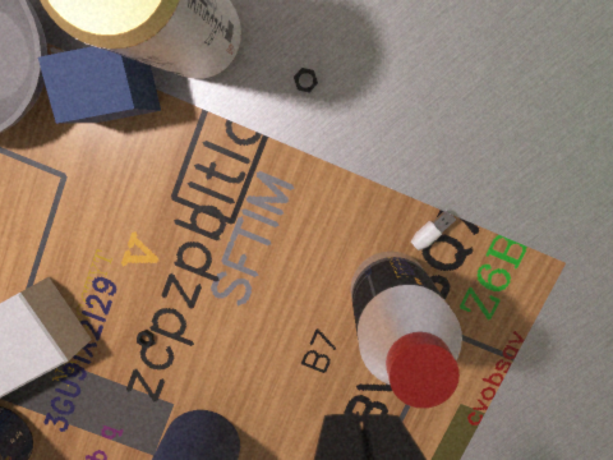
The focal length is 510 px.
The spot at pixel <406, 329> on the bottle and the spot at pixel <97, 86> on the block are 20cm apart.
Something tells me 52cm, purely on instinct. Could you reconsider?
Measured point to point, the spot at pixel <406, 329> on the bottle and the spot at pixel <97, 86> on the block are 20cm apart.
